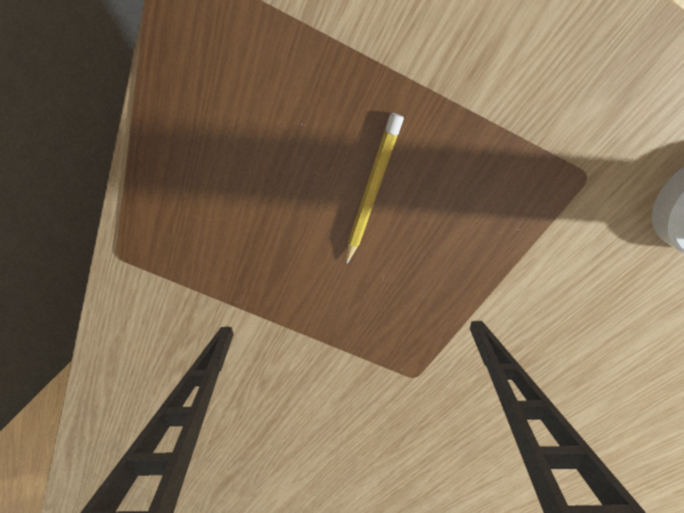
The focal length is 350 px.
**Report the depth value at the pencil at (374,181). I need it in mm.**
about 297 millimeters

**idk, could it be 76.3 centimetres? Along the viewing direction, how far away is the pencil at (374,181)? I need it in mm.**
about 297 millimeters

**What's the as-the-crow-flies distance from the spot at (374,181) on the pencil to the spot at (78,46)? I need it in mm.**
about 650 millimeters

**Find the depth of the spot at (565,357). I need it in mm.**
about 388 millimeters

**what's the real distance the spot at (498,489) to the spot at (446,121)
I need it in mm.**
about 541 millimeters

